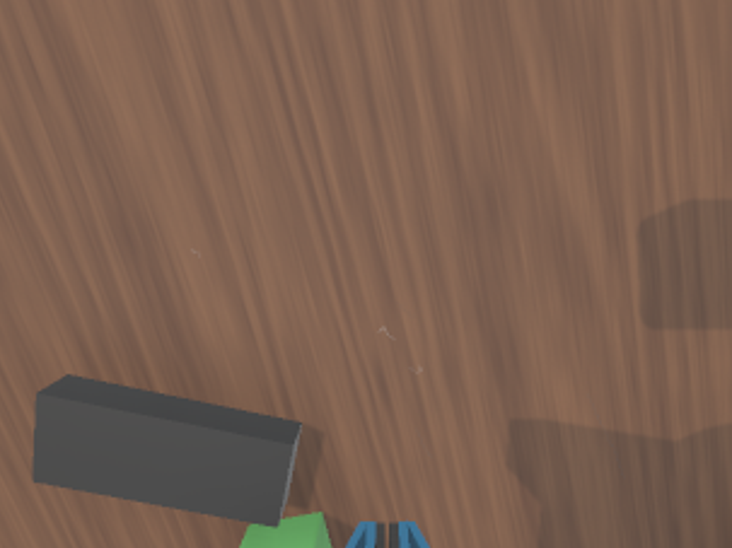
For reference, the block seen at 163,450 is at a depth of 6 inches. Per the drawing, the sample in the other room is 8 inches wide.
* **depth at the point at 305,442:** 7 inches
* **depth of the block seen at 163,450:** 6 inches
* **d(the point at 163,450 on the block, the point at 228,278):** 2 inches
